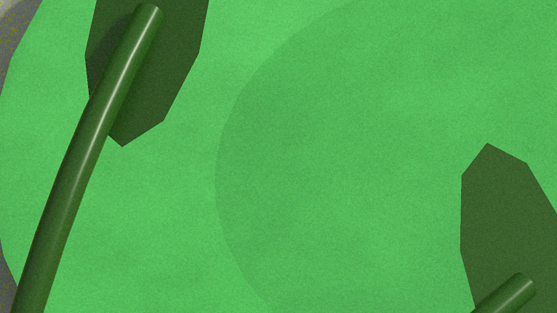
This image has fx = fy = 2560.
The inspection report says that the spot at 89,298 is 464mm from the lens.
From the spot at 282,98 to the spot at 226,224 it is 35mm.
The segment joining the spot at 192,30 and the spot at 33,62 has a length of 266mm.
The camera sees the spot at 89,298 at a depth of 464mm.
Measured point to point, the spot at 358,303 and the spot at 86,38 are 82mm apart.
